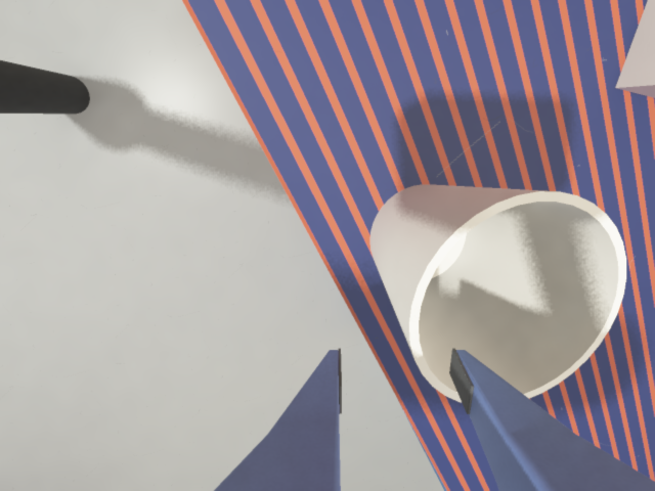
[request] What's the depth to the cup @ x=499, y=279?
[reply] Roughly 17.5 cm
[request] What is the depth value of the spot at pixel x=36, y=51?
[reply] Roughly 89 cm
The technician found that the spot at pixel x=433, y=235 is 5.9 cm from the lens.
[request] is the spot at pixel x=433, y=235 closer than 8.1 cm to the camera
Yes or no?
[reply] Yes
